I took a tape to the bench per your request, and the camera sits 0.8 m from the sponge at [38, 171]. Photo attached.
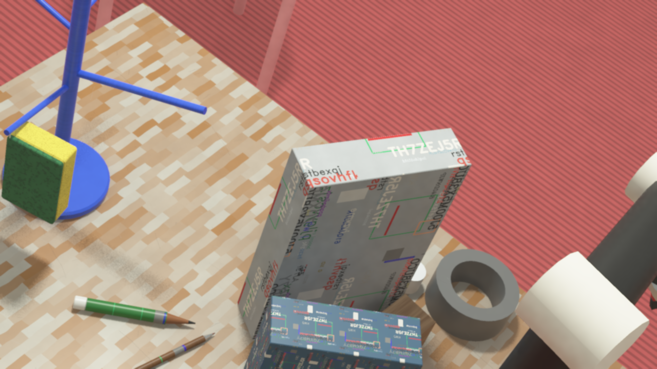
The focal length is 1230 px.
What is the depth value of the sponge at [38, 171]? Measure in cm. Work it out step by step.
Distance = 80.0 cm (from the question)
No estimate is needed, so the answer is 80.0 cm.
